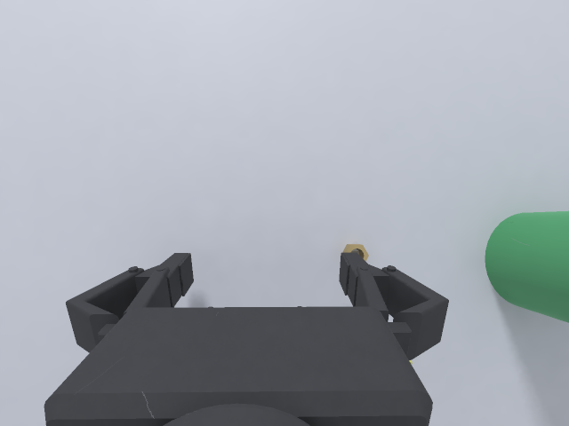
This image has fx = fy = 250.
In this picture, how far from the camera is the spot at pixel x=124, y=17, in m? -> Roughly 0.183 m.
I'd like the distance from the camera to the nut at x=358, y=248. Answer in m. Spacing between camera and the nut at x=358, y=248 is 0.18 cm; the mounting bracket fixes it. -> It looks closer to 0.184 m, so I'd double-check that 0.18 cm.
